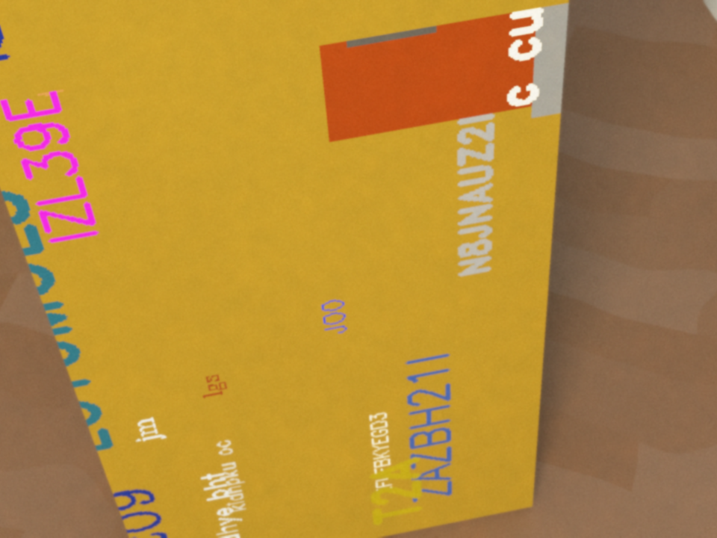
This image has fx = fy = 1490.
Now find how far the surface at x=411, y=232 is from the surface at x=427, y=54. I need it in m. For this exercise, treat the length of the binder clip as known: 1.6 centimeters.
0.041 m
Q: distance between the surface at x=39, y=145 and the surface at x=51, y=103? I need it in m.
0.009 m
